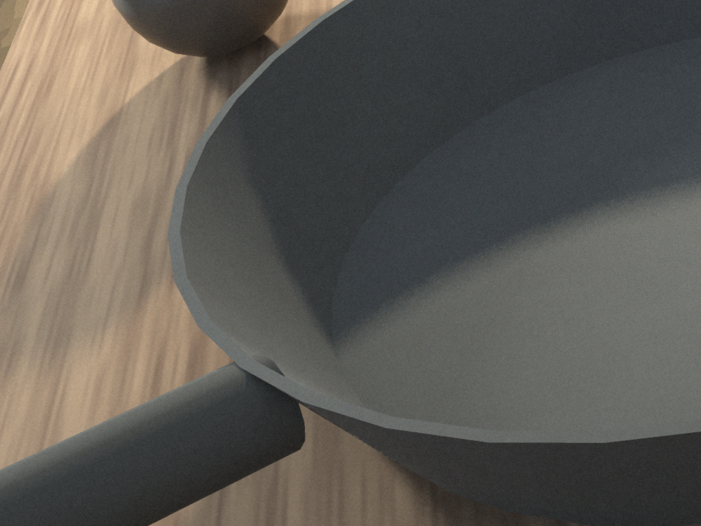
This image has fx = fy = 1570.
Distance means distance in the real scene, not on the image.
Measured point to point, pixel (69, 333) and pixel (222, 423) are 138 mm apart.
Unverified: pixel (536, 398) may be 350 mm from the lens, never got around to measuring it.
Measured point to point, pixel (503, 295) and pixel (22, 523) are 138 mm apart.
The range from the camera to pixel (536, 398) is 340 mm.
